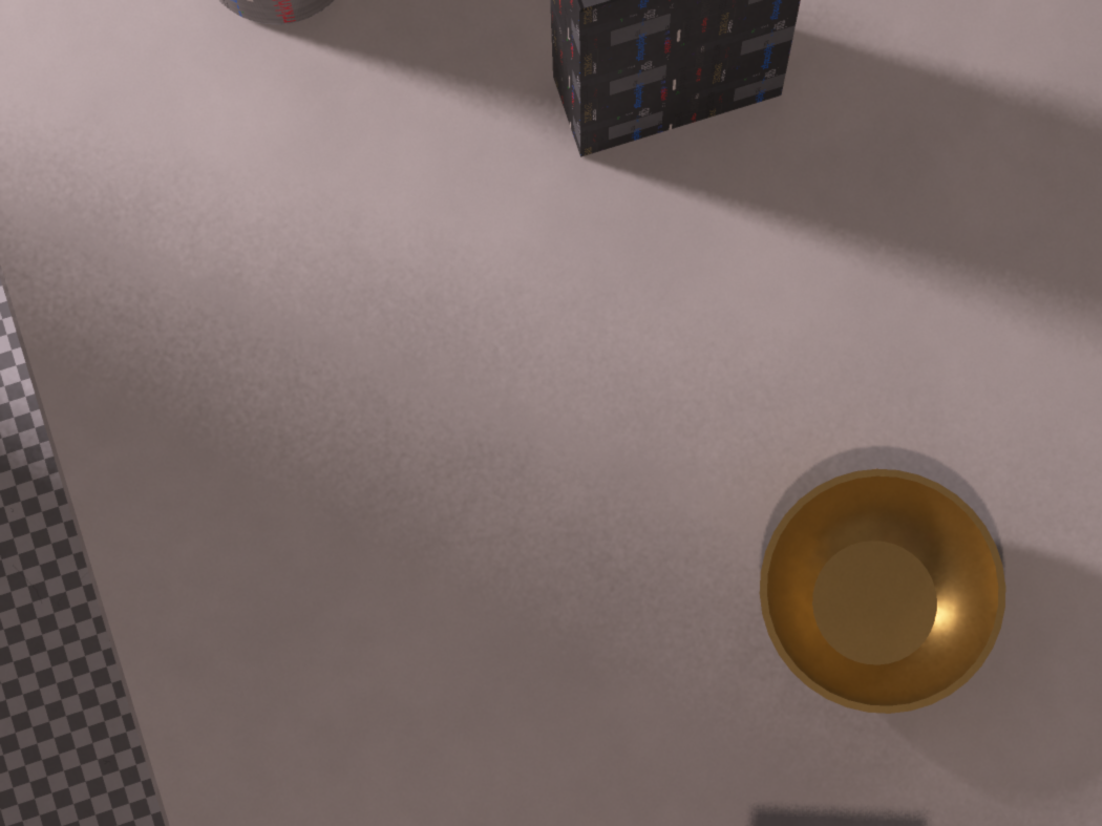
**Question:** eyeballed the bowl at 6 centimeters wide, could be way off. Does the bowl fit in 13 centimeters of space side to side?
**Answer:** Yes.

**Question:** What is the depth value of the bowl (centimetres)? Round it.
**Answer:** 113

